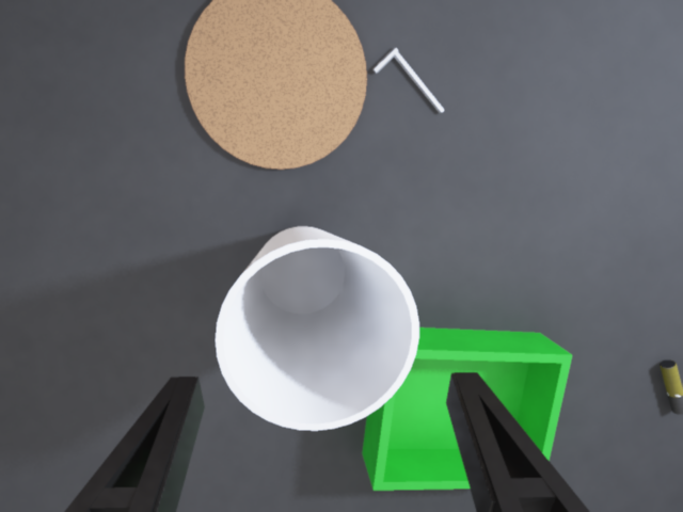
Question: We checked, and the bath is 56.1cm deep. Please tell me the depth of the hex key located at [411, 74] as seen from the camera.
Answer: approximately 27.7cm

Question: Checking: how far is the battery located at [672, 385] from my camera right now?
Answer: approximately 35cm

